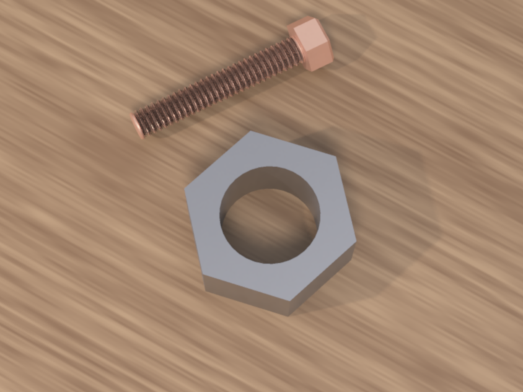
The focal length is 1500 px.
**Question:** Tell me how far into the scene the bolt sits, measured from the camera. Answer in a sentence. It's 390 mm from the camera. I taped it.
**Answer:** That's 390 mm.

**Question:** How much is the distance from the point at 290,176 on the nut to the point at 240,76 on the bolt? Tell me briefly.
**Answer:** 32 mm

